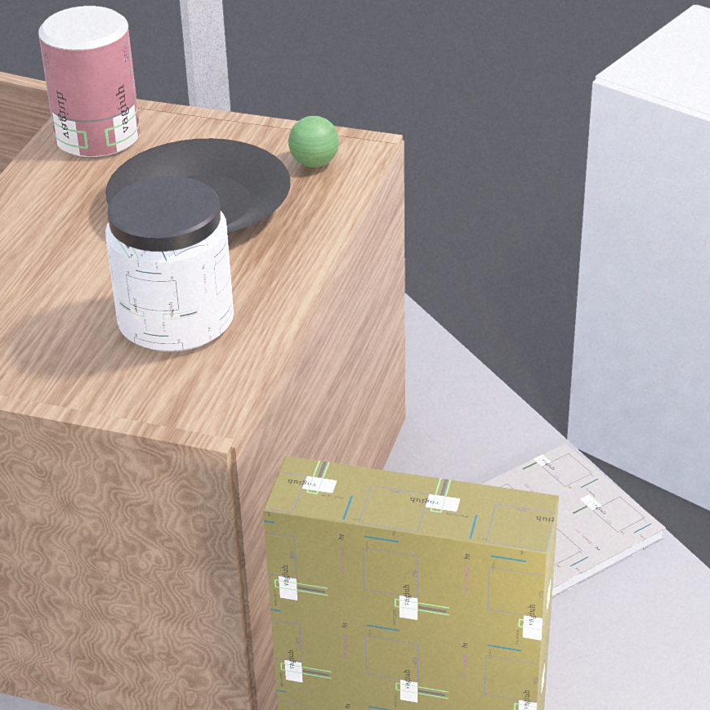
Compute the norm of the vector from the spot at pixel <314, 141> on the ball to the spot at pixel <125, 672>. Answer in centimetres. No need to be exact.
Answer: About 45 centimeters
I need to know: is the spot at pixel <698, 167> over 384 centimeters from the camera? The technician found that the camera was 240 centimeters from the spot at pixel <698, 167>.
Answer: No
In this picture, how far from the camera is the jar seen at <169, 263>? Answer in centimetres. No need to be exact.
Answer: About 118 centimeters
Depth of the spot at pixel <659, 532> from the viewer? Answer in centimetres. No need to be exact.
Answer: About 152 centimeters
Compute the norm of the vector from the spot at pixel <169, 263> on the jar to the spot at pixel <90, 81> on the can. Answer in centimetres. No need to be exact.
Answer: About 29 centimeters
